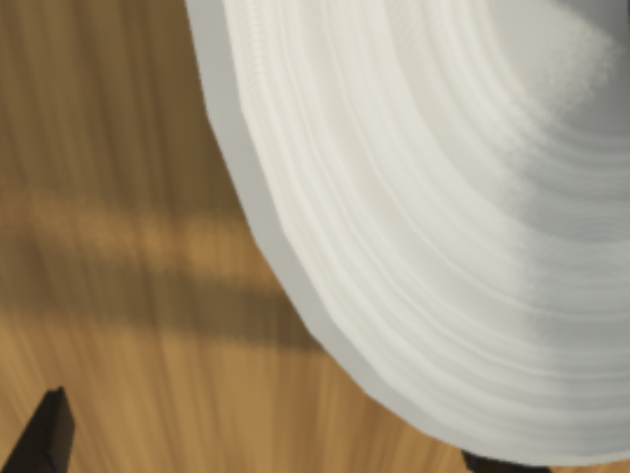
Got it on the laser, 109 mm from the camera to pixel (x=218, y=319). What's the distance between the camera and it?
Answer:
109 mm
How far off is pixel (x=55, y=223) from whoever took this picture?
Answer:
92 mm
